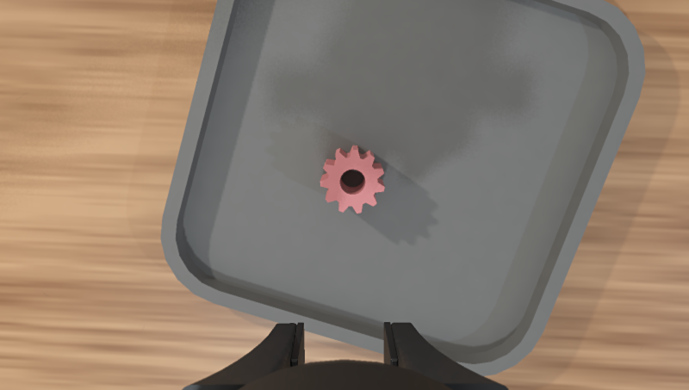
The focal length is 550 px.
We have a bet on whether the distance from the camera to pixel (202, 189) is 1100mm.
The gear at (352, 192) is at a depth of 230mm.
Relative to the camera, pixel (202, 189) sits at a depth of 243mm.
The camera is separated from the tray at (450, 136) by 237mm.
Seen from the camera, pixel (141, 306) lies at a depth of 258mm.
